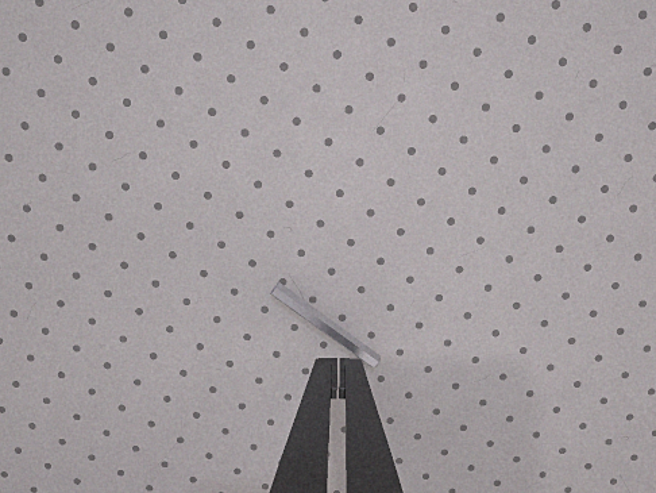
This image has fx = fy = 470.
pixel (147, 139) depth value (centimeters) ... 16.3
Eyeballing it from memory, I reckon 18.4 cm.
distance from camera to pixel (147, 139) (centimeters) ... 16.3
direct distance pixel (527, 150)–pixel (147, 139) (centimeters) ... 13.1
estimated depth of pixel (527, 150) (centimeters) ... 15.9
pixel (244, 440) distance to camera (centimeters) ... 19.2
